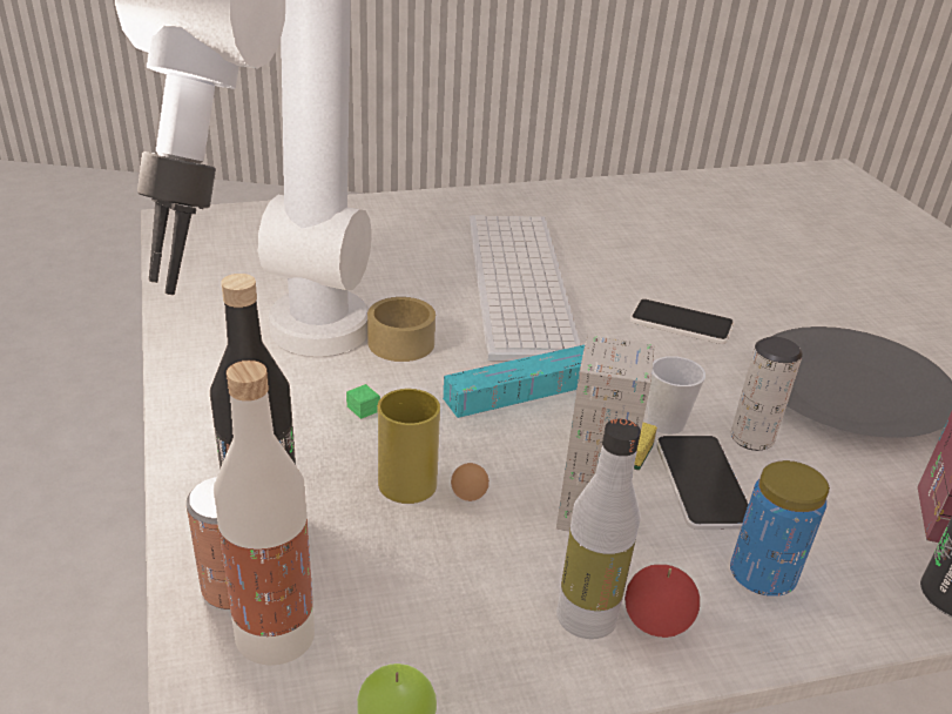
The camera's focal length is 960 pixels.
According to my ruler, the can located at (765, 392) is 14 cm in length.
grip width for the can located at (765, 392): 5 cm
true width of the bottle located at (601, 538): 6 cm
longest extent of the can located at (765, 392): 14 cm
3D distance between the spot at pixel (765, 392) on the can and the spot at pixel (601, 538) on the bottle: 39 cm
